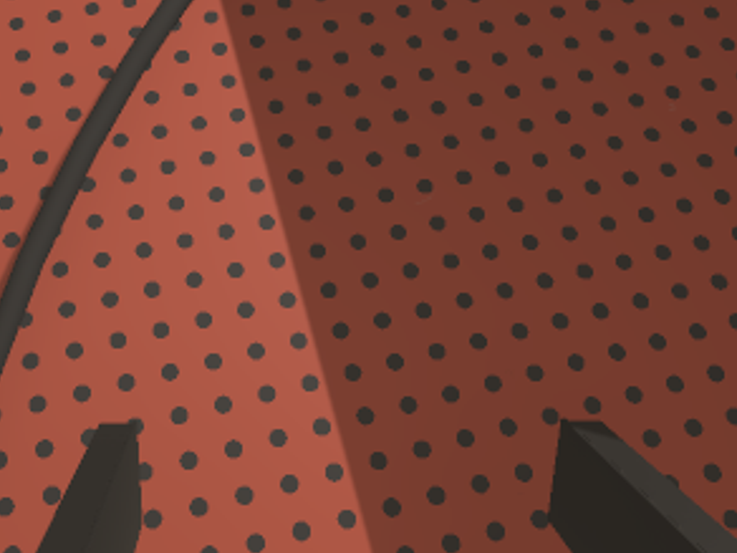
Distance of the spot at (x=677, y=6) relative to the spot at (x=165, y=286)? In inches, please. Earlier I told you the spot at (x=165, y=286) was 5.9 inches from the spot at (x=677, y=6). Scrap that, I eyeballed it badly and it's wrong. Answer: Approximately 6.4 inches
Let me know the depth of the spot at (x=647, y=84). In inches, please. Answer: Approximately 7.6 inches
